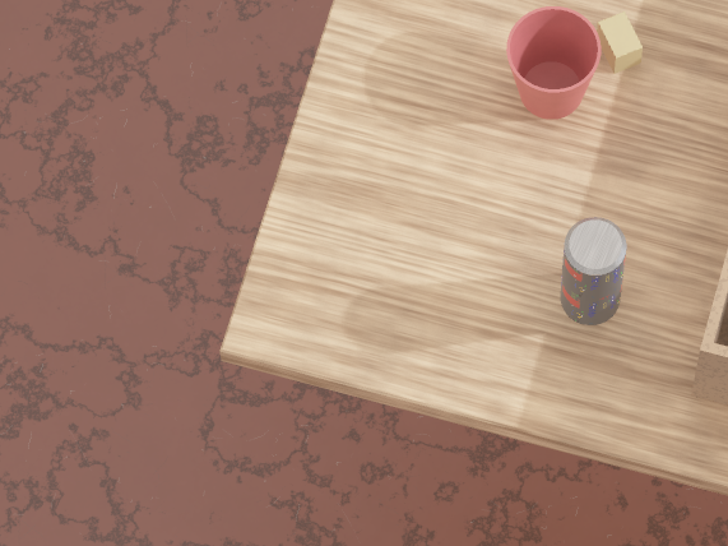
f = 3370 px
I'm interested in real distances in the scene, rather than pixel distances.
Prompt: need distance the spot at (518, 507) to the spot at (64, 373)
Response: ~0.52m.

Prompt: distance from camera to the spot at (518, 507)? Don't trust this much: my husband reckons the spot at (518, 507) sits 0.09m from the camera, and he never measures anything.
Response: ~3.67m.

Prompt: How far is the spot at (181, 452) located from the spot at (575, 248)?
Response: ~0.95m.

